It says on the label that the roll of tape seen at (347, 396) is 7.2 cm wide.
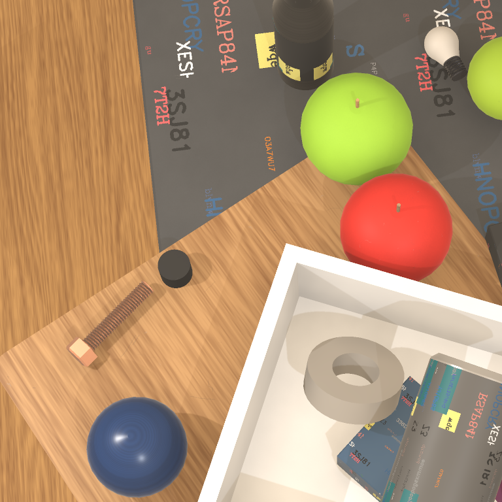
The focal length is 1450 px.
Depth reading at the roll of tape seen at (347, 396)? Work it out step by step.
True size: about 7.2 cm (from the question)
Endpoints: (306, 368), (400, 392)
Size in the image = sqrt((400 - 306)^2 + (392 - 368)^2) = 97 px
Distance = focal length * true size / size in the image = 1450 * 7.2 / 97 = 107.6 cm
